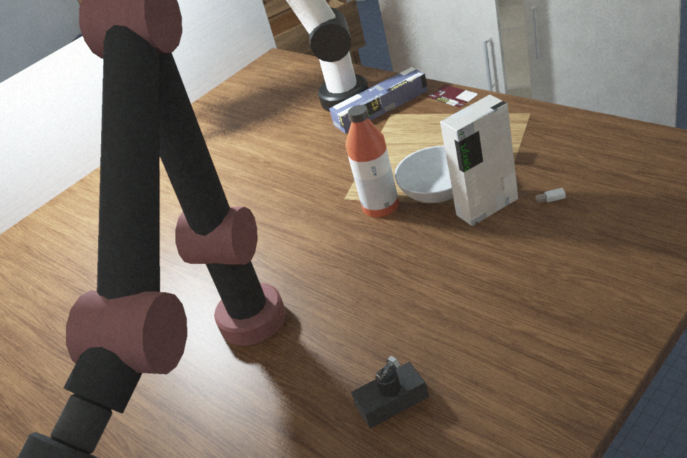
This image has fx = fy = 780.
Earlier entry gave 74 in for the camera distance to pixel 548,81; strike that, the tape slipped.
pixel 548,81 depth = 97.8 in
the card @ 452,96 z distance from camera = 59.8 in
